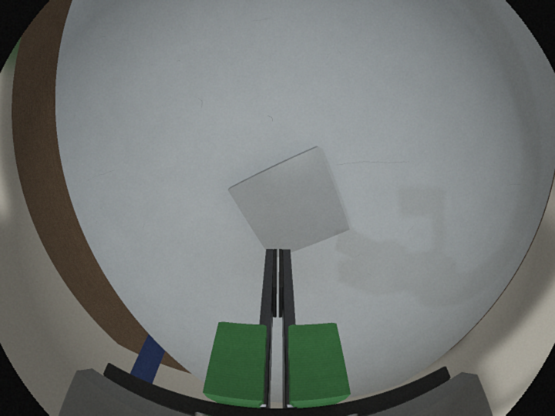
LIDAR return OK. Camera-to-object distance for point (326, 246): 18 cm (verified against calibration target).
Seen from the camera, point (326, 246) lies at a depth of 18 cm.
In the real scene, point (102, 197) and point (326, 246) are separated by 27 cm, point to point.
